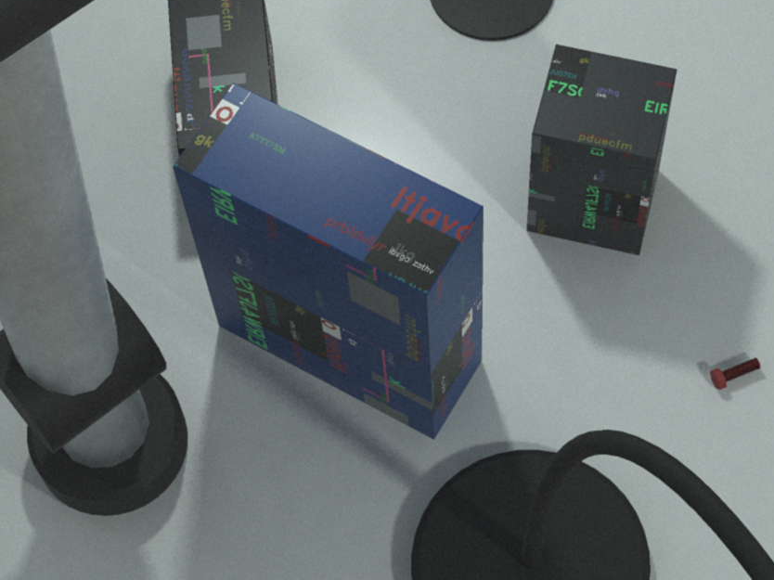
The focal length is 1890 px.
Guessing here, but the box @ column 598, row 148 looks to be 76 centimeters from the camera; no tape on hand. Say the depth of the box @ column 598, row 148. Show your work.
Actual size: about 7.9 cm
Edge pixels: (532, 136), (660, 162)
Apparent size = sqrt((660 - 532)^2 + (162 - 136)^2) = 131 px
Depth = focal length * actual size / apparent size = 1890 * 7.9 / 131 = 114.0 cm
